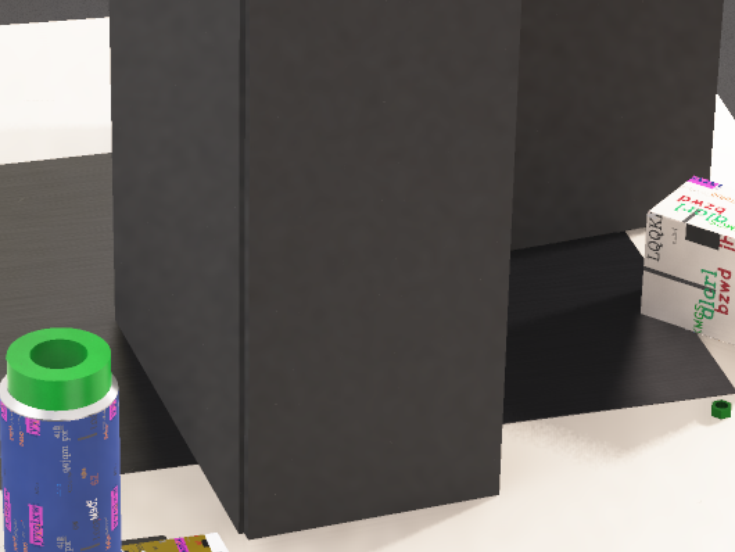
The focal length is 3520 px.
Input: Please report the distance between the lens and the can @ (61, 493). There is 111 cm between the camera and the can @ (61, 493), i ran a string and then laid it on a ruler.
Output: 111 cm
